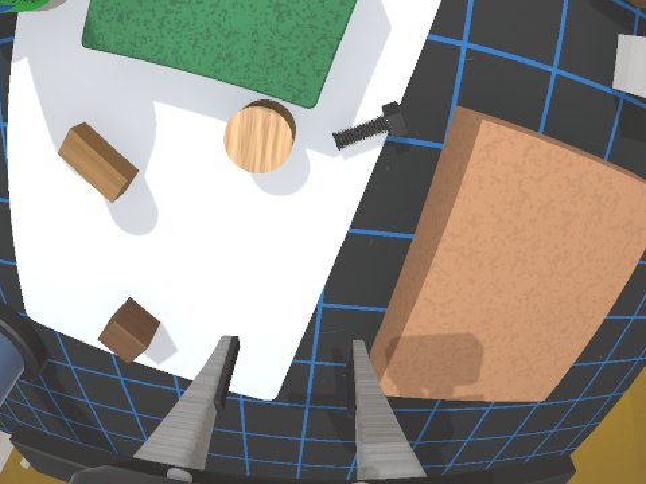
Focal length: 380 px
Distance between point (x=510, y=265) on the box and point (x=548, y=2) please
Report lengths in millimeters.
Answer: Roughly 144 millimetres.
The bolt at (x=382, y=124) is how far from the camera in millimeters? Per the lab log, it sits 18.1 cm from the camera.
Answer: You said it's 181 millimetres.
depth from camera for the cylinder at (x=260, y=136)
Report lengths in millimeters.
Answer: It's 173 millimetres away.
